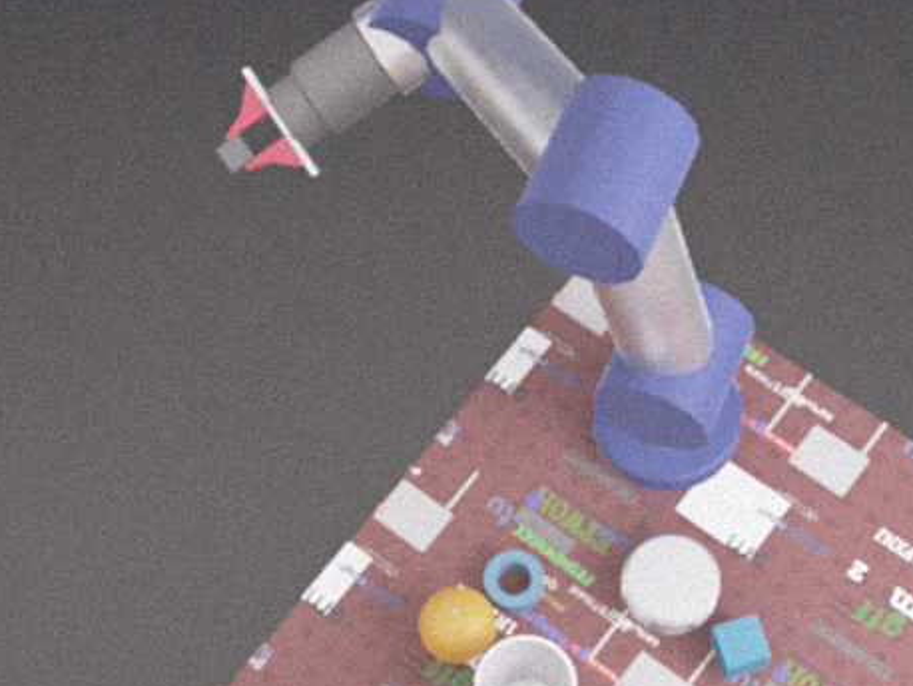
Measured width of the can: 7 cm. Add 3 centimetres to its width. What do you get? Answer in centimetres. 10
